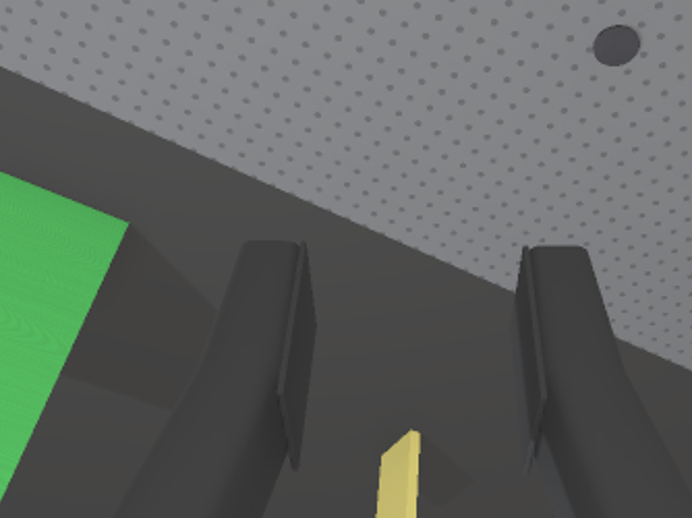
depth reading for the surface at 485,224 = 0.426 m
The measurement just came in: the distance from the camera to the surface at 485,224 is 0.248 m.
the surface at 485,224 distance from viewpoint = 0.248 m
